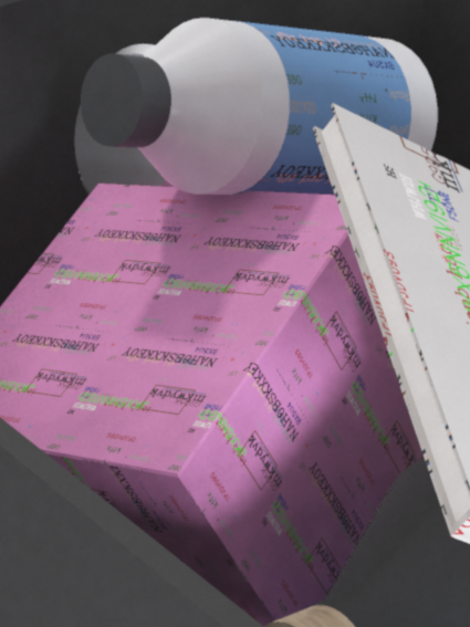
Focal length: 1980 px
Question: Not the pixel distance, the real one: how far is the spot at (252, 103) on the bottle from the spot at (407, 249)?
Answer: 0.167 m.

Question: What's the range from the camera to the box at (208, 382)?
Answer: 0.617 m.

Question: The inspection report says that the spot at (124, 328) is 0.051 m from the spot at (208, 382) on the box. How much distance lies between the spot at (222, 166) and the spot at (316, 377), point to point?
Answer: 0.079 m.

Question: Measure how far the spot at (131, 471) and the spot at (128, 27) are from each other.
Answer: 0.253 m.

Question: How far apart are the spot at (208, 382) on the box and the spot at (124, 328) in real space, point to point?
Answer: 0.051 m.

